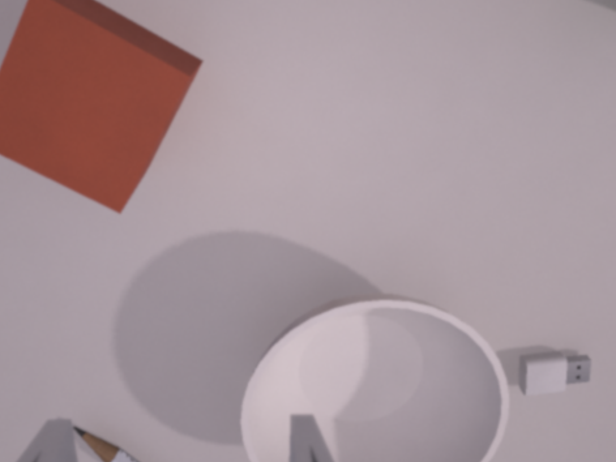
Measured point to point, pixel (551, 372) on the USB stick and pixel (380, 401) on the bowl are 7.8 centimeters apart.
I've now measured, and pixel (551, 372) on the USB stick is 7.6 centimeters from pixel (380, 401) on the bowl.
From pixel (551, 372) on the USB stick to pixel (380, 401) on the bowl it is 7.6 centimeters.
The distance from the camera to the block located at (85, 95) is 16.9 centimeters.
